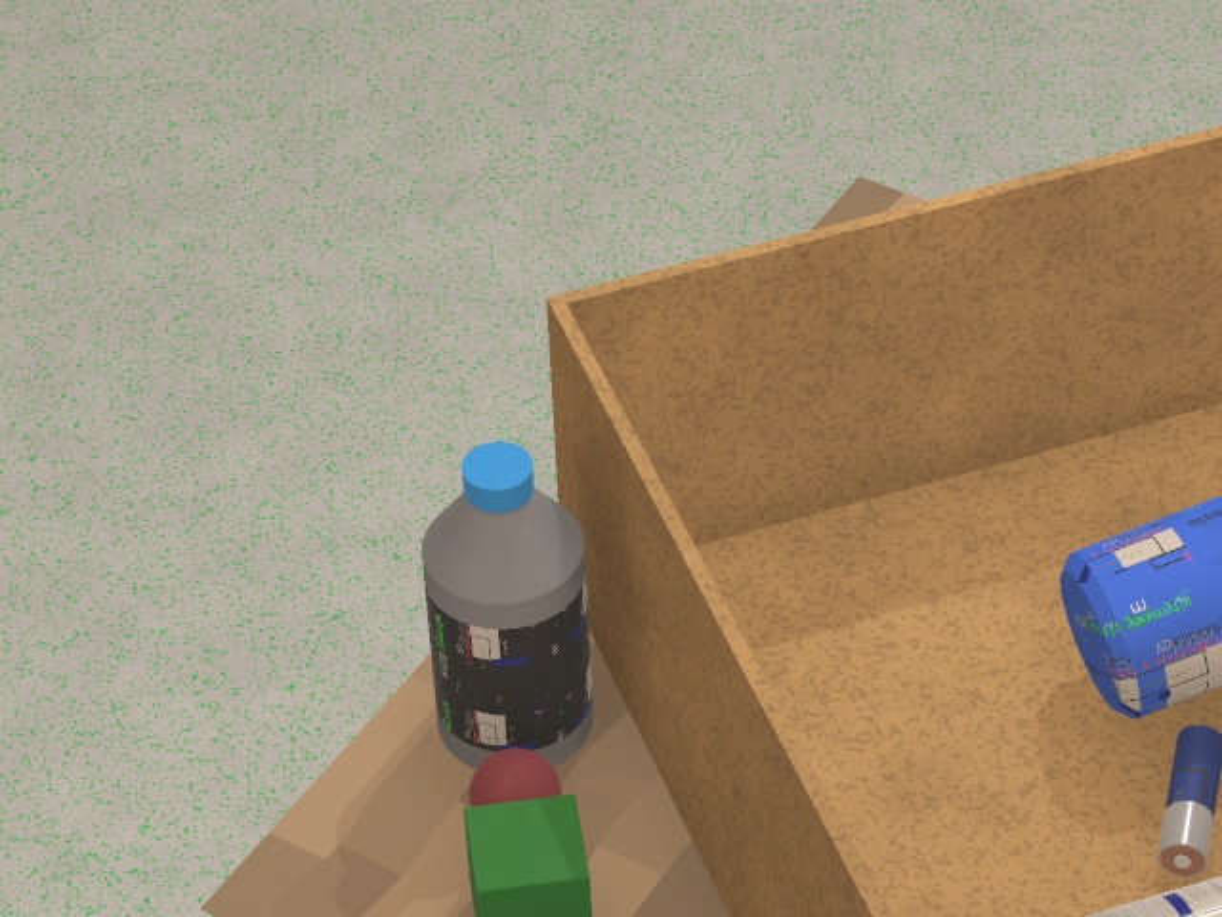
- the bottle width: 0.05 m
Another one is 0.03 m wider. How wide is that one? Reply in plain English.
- Going by the figure you gave, it's 0.08 m.
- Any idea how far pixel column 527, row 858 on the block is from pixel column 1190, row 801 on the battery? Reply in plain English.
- The distance from pixel column 527, row 858 on the block to pixel column 1190, row 801 on the battery is 0.21 m.
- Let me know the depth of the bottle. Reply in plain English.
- Seen from the camera, the bottle lies at a depth of 1.2 m.
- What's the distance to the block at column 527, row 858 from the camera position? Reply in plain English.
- In camera coordinates, the block at column 527, row 858 has a depth of 1.18 m.
